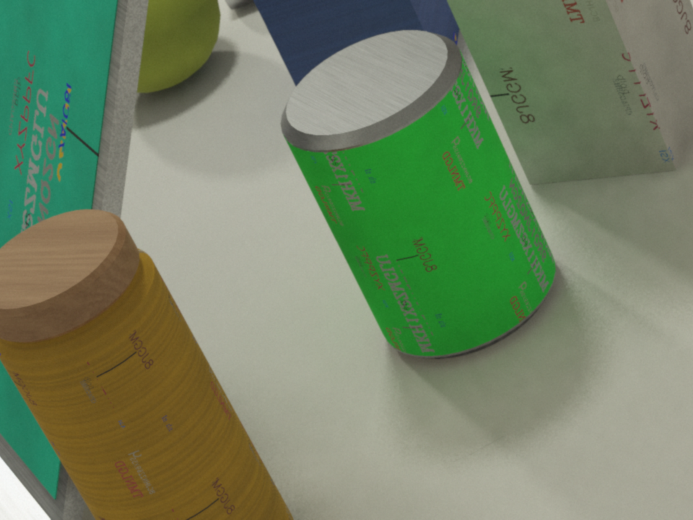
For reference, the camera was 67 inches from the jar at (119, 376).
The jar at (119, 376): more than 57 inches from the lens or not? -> Yes.
